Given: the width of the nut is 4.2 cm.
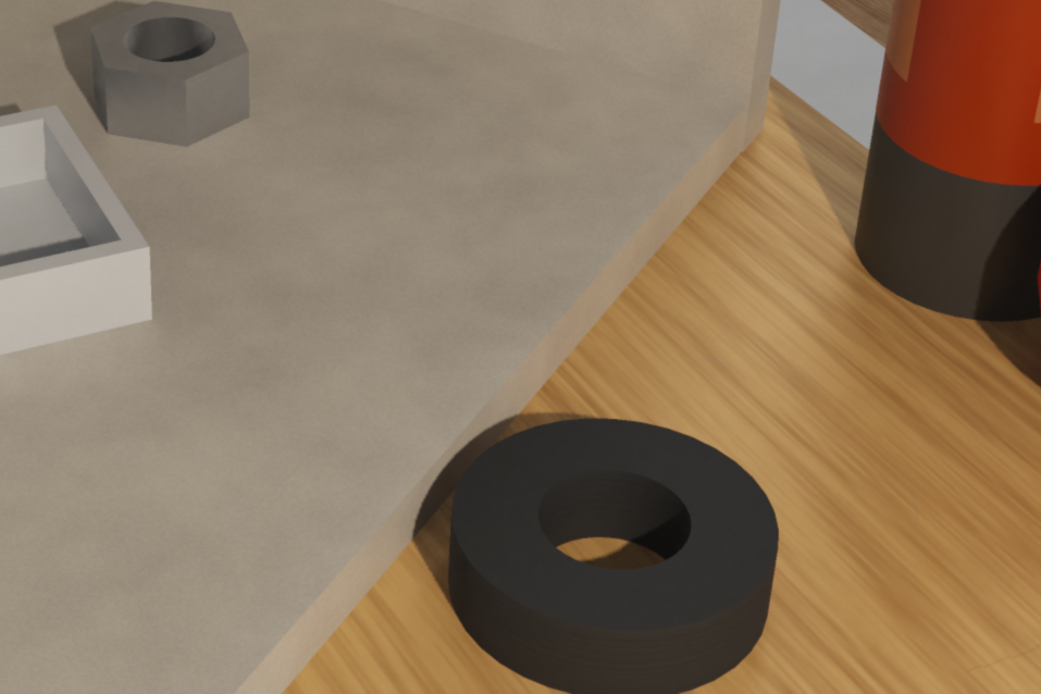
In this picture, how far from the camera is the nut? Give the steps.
True span = 4.2 cm (as stated)
Opposite edges: (93, 73), (248, 73)
Apparent span = 248 - 93 = 155 px
Focal length ≈ 2390 px
Depth = focal length * true span / apparent span = 2390 * 4.2 / 155 = 64.8 cm
